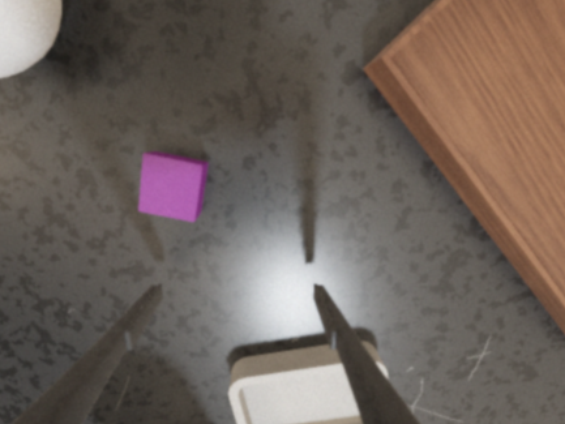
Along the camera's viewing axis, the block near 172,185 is 12 centimeters out.
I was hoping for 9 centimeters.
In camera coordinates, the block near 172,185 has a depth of 12 centimeters.
